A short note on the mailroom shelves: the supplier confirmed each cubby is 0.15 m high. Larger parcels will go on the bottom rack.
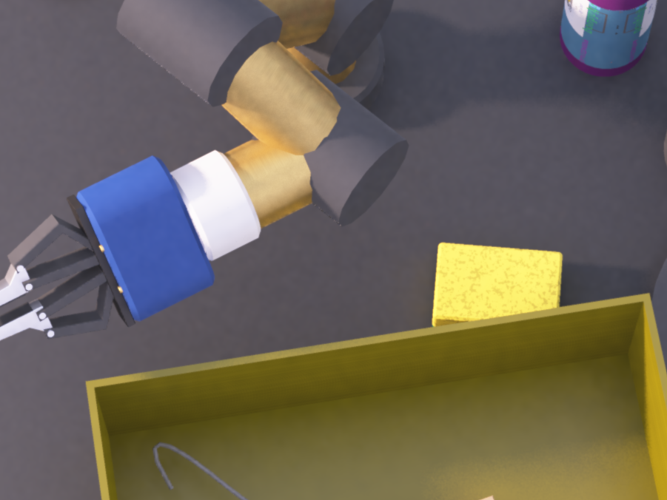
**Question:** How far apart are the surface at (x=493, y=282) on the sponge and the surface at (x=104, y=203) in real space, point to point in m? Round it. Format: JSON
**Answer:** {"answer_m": 0.3}

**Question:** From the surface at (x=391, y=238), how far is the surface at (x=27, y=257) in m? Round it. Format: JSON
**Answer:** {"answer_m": 0.3}

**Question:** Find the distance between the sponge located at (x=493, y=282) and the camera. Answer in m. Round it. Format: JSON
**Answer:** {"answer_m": 2}

